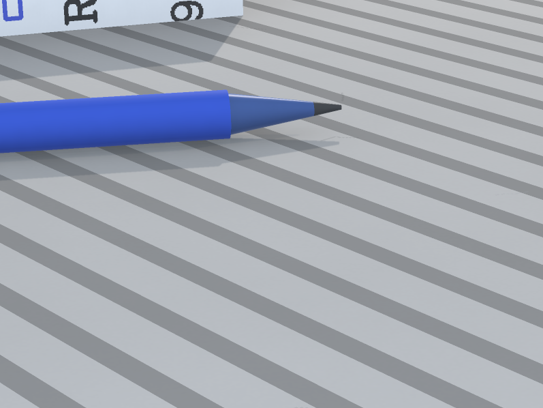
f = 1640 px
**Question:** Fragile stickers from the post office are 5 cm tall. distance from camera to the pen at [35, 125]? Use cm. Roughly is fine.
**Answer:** Around 33 cm

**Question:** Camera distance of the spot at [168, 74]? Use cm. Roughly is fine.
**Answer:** Around 39 cm

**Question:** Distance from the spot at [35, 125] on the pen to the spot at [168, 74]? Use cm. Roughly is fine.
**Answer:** Around 6 cm

